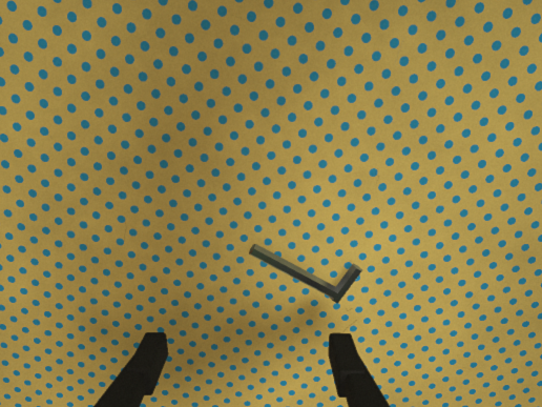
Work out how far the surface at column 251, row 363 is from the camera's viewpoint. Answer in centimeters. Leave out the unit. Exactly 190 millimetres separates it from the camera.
19
